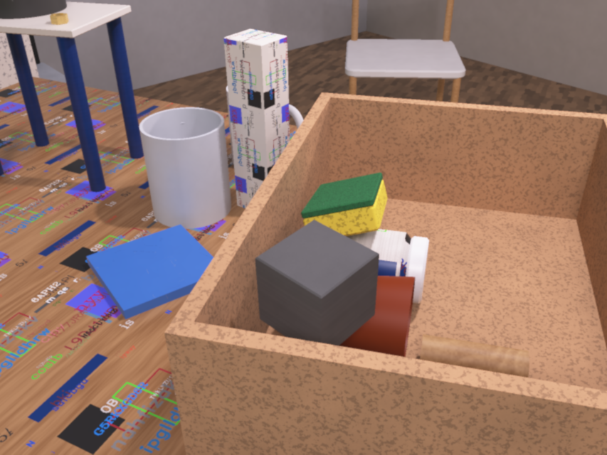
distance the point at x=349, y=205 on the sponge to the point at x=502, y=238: 0.229 m
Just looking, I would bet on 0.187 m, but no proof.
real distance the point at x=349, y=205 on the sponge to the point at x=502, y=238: 0.229 m
